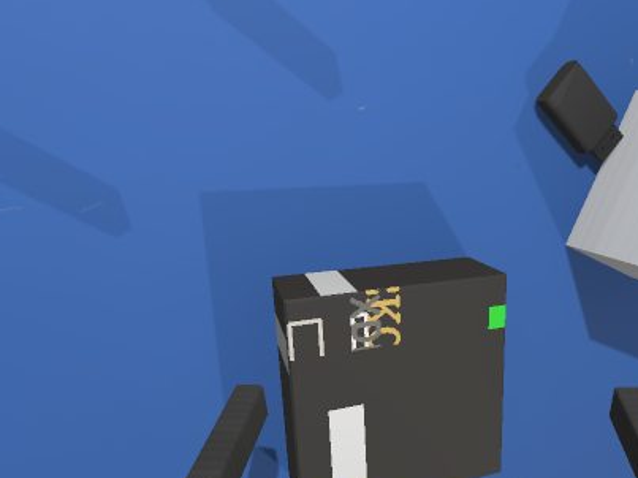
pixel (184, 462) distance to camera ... 191 mm
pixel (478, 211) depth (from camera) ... 196 mm
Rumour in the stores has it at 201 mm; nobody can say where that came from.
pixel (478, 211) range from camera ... 196 mm
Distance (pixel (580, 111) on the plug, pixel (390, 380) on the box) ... 123 mm
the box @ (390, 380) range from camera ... 166 mm
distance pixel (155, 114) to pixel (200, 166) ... 19 mm
